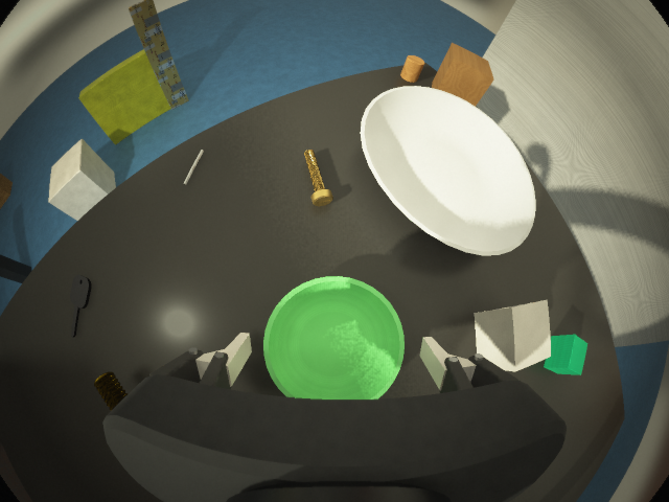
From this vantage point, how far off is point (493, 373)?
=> Around 8.8 centimeters.
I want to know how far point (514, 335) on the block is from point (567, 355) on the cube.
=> Around 10.2 centimeters.
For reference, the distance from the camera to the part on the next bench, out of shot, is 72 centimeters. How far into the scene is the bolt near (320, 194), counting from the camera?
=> Around 16.8 centimeters.
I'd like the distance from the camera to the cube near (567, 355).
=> Around 14.1 centimeters.
